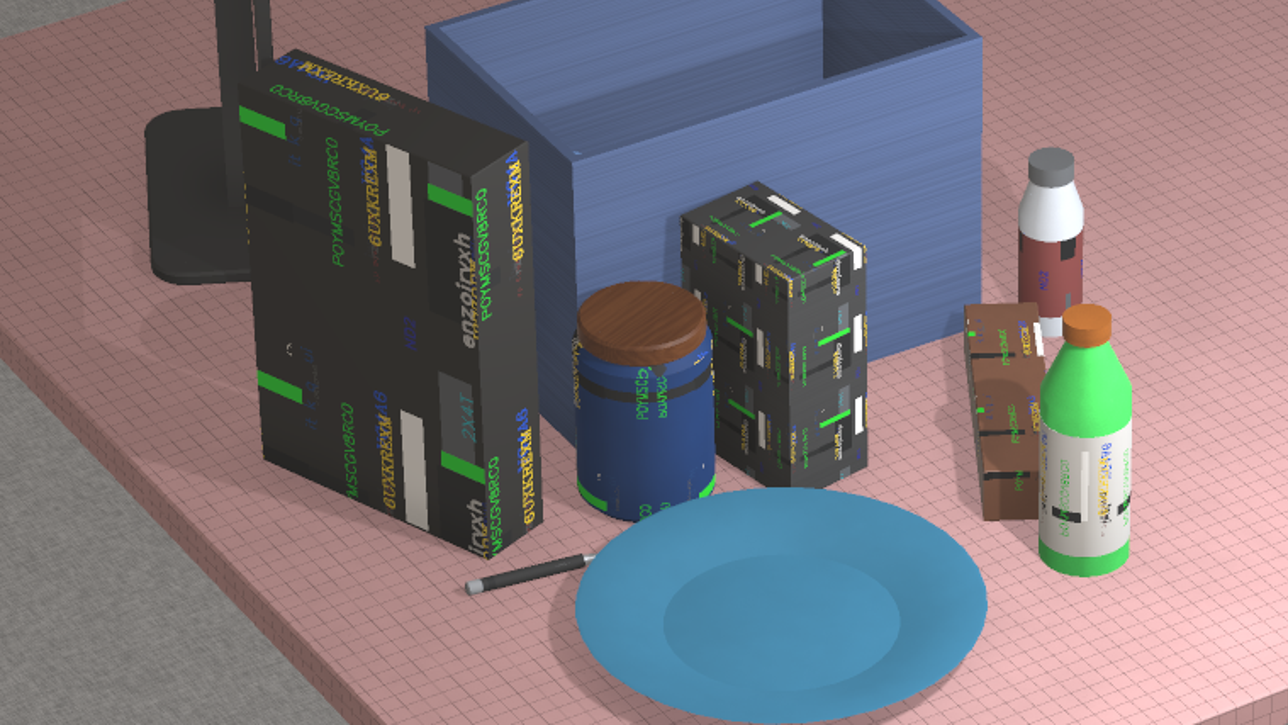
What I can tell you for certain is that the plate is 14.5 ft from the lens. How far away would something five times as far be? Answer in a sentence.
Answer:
Going by the figure you gave, it's 72.5 ft.
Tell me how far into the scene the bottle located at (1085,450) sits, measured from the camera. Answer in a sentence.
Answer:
The camera is 14.4 ft from the bottle located at (1085,450).
